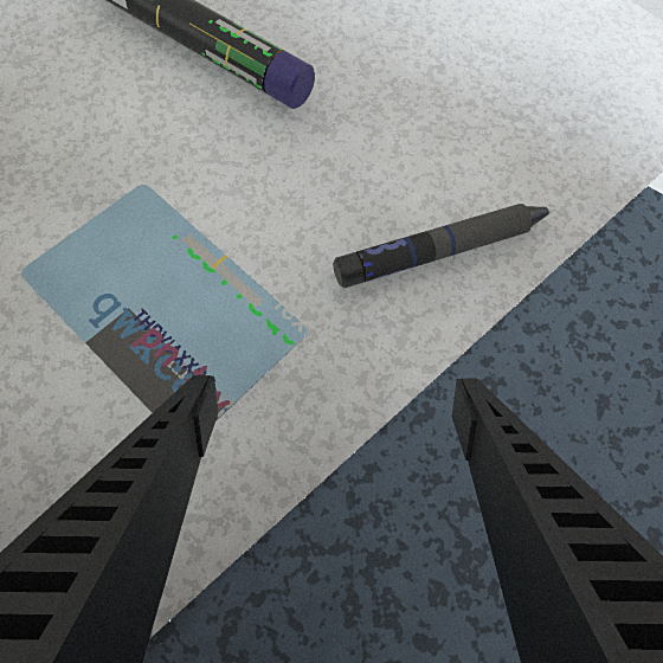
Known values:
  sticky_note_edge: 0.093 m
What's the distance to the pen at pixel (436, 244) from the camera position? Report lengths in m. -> 0.183 meters
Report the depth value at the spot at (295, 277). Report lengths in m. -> 0.187 meters
